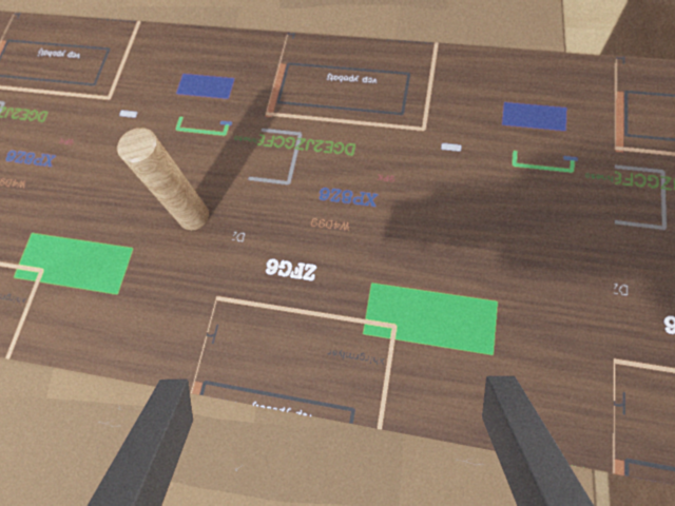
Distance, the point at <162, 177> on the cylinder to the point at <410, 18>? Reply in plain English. A straight line from the point at <162, 177> on the cylinder to the point at <410, 18> would be 201 mm long.
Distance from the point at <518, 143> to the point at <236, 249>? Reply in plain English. In the real scene, the point at <236, 249> and the point at <518, 143> are separated by 172 mm, point to point.
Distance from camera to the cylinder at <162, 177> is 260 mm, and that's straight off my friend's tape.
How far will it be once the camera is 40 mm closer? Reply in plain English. That comes to 220 mm.
